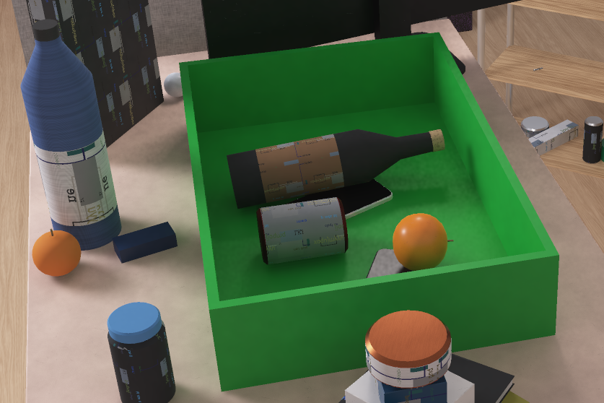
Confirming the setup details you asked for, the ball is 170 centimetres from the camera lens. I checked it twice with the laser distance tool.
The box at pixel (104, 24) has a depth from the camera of 155 centimetres.
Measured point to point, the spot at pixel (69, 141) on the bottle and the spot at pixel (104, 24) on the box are 26 centimetres apart.
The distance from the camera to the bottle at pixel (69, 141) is 134 centimetres.
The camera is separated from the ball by 170 centimetres.
